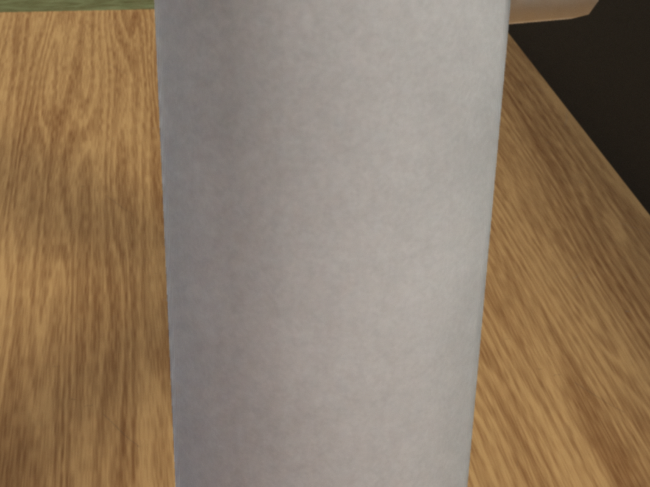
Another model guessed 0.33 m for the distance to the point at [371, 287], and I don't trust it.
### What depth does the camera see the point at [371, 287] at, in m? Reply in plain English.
The range from the camera to the point at [371, 287] is 0.178 m.

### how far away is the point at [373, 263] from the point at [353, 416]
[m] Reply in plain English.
The Euclidean distance from the point at [353, 416] to the point at [373, 263] measures 0.025 m.

